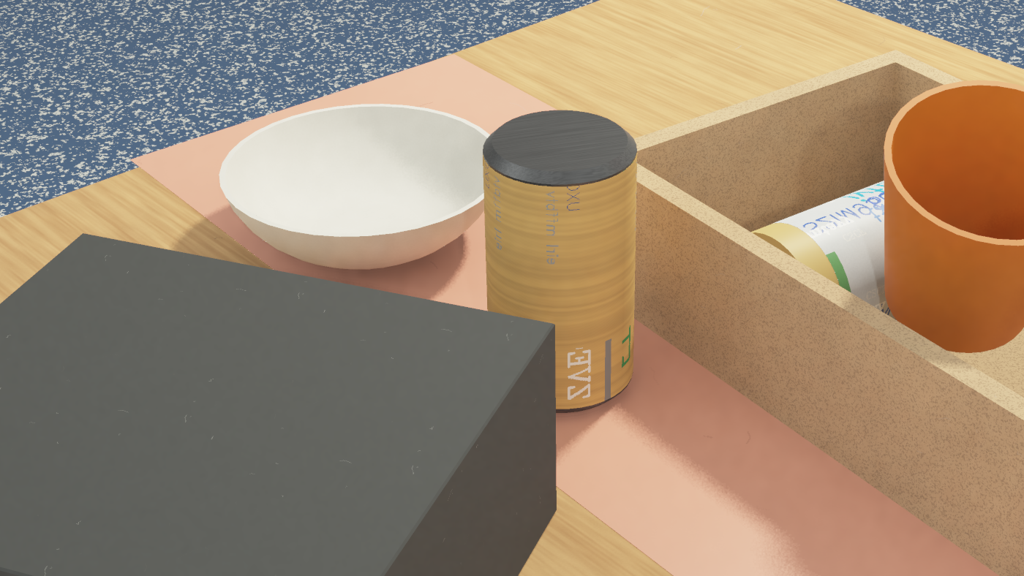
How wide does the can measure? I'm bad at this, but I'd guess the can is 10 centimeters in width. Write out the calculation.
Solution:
Distance ≈ 79.5 cm
Edge pixels: (486, 261), (634, 261)
Apparent size = 634 − 486 = 148 px
Focal length ≈ 1830 px
Physical size = distance × apparent size / focal length = 79.5 × 148 / 1830 = 6.4 cm
